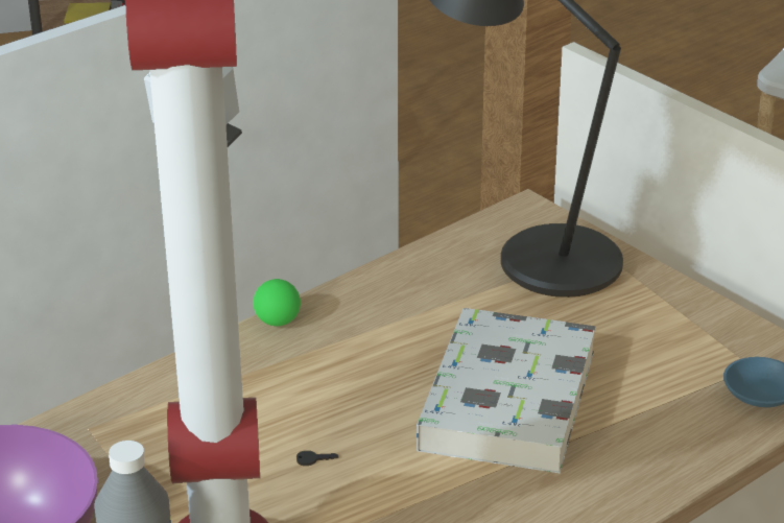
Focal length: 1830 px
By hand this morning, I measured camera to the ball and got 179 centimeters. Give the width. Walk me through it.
Distance from the camera = 179.0 cm (given)
Endpoints: (260, 286), (293, 318)
Apparent size = √((293 − 260)² + (318 − 286)²) = 46 px
Real size = distance from the camera × apparent size / focal length = 179.0 × 46 / 1830 = 4.5 cm
